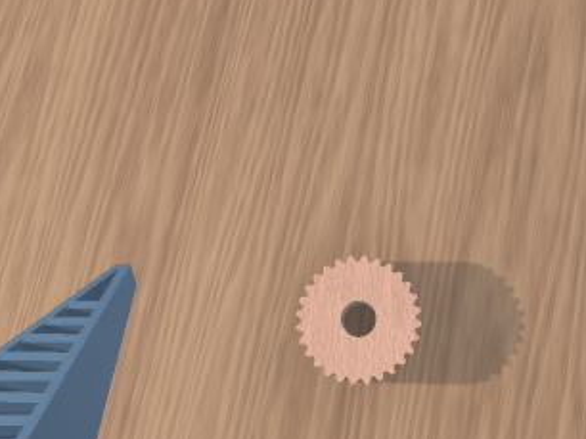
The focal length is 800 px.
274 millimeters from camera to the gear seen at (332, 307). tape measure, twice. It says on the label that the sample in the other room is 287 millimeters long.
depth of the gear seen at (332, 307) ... 274 millimeters
